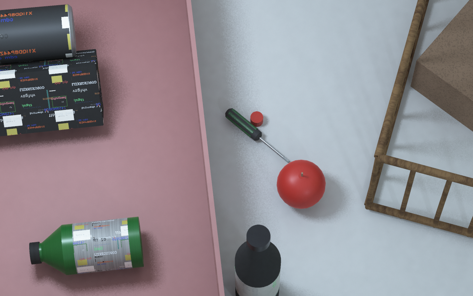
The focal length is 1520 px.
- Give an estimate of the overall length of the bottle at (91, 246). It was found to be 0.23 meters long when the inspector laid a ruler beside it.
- 0.23 meters.
